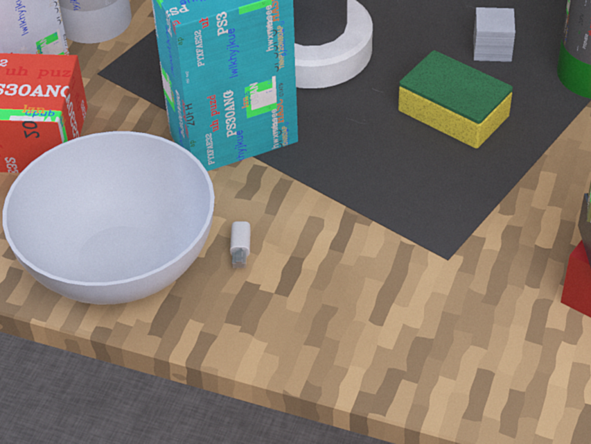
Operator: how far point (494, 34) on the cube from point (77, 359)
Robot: Roughly 119.1 cm.
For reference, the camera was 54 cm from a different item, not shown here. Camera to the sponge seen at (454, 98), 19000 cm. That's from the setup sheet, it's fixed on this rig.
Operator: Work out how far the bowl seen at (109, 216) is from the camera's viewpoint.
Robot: 112.1 cm.
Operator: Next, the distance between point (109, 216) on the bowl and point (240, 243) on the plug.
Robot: Looks like 12.2 cm.
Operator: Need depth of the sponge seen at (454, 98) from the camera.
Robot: I think there's been a mix-up: it looks like 116.5 cm, not 19000 cm.
